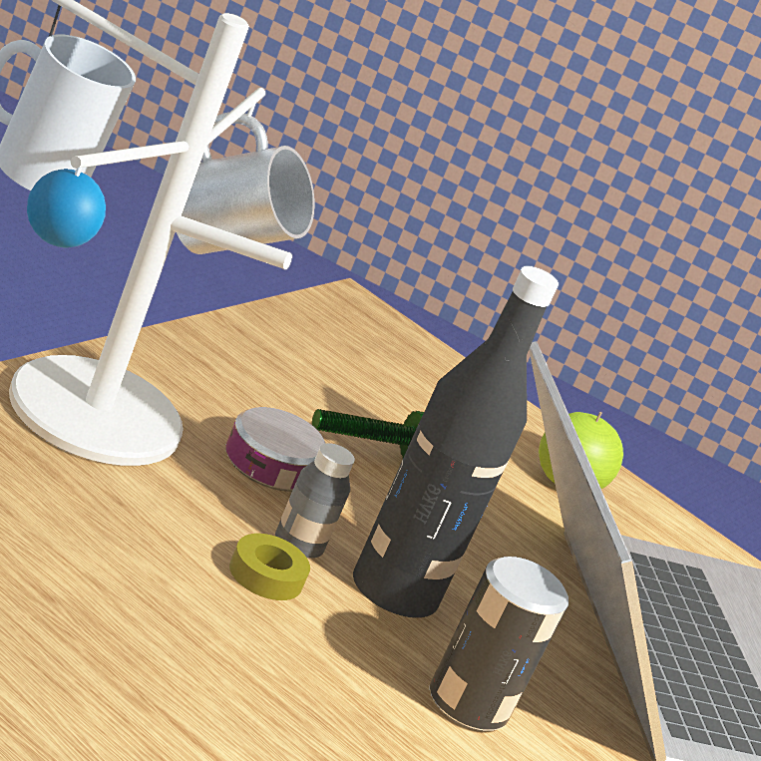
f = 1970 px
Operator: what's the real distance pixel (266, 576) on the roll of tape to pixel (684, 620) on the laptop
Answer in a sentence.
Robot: They're about 41 cm apart.
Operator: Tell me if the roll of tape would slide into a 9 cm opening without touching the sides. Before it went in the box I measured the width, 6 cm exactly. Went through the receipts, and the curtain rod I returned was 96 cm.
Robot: yes
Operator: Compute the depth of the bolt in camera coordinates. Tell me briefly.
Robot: Depth: 180 cm.
